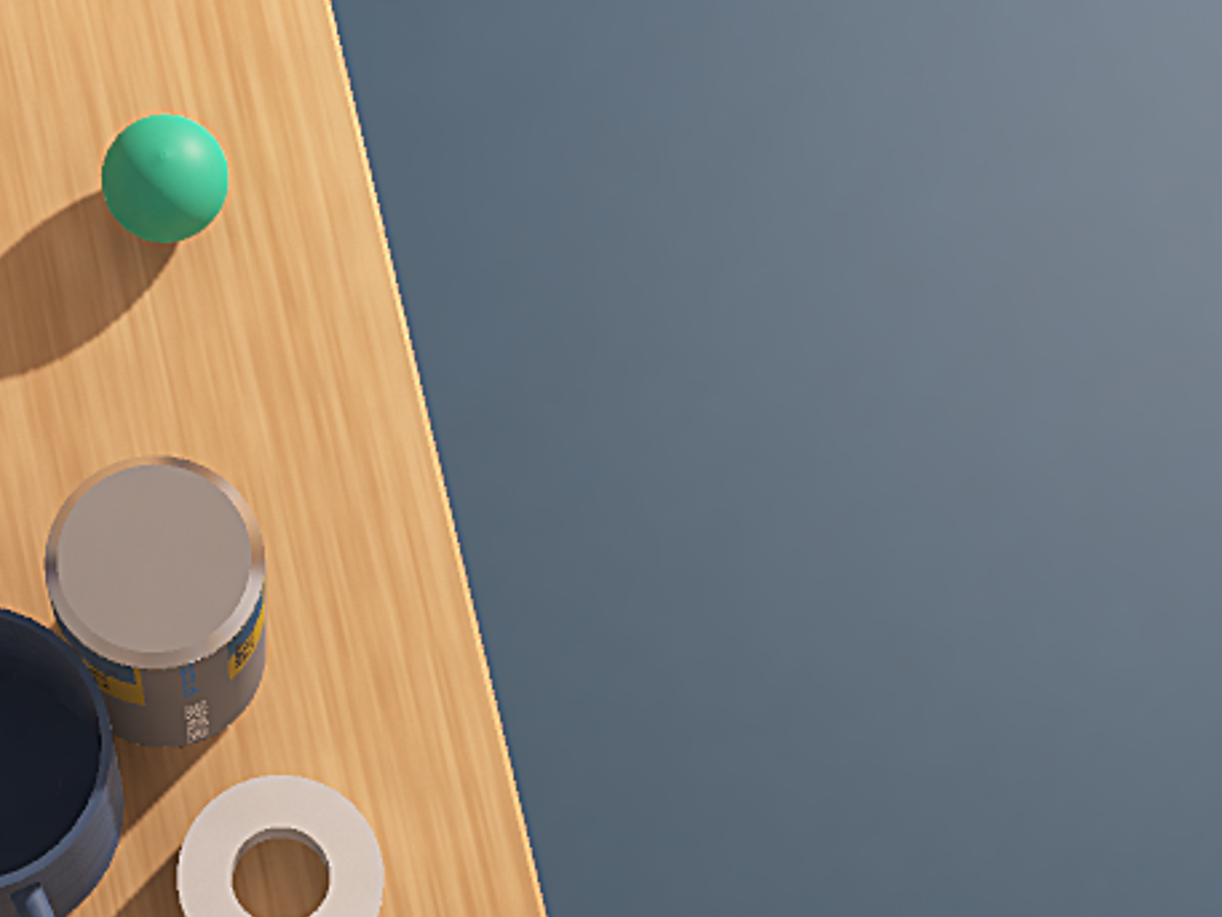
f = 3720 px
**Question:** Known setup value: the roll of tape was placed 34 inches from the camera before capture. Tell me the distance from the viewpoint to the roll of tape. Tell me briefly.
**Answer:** 34 inches.

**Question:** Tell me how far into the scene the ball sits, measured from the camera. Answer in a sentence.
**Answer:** The camera is 34.9 inches from the ball.

